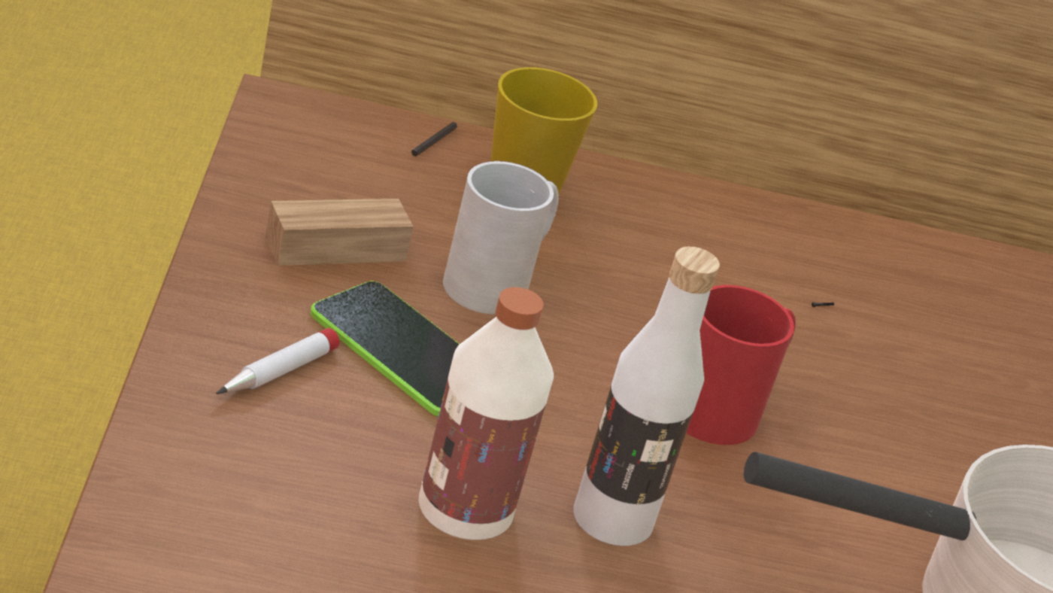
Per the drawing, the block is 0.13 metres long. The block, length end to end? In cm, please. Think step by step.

True size ~ 13.0 cm (from the question)
Answer: 13.0 cm
